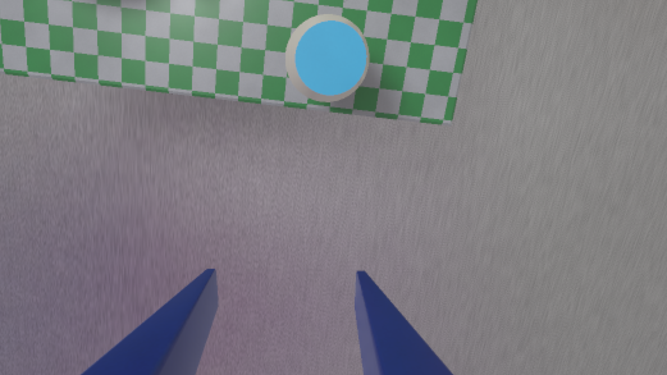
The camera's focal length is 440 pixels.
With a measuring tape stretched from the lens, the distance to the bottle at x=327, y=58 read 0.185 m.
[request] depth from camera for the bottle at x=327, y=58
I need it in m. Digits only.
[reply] 0.185
